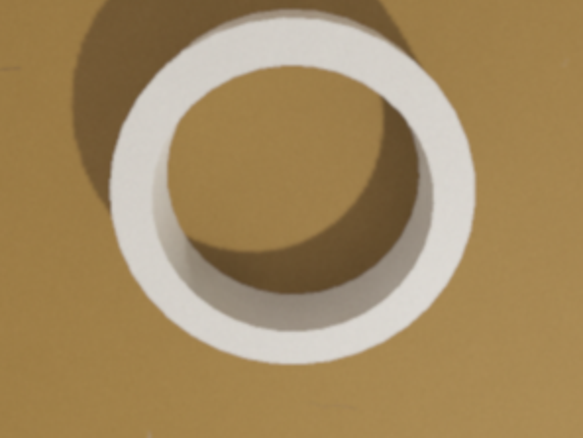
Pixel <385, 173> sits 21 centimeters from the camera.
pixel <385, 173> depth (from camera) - 21 centimeters
